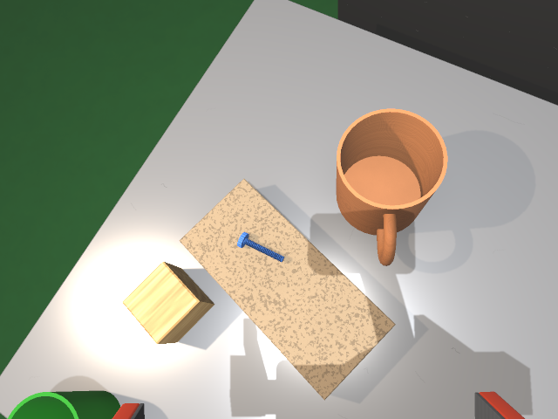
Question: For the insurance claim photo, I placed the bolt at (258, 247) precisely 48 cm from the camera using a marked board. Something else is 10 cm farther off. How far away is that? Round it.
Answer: 58 cm

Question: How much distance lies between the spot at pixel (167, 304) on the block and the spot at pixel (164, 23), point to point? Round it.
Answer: ~183 cm

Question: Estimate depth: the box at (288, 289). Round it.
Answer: ~47 cm

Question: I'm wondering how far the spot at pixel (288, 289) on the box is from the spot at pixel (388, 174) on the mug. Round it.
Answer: ~20 cm

